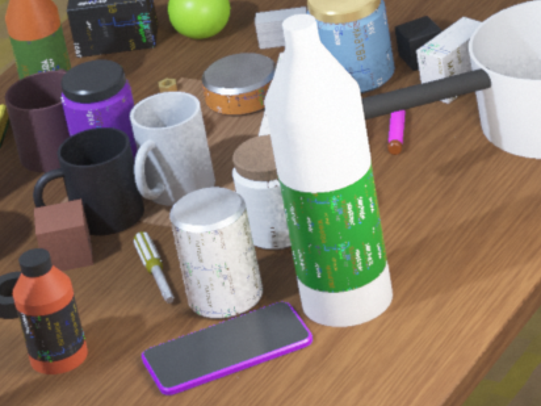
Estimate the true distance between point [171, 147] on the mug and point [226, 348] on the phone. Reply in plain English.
In the real scene, point [171, 147] on the mug and point [226, 348] on the phone are separated by 0.28 m, point to point.
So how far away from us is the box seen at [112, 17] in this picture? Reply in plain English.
The camera depth at the box seen at [112, 17] is 2.87 m.
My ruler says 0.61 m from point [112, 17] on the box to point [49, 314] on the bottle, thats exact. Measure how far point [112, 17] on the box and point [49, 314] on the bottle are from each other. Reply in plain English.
Measured in 3D, the distance from point [112, 17] on the box to point [49, 314] on the bottle is 0.61 m.
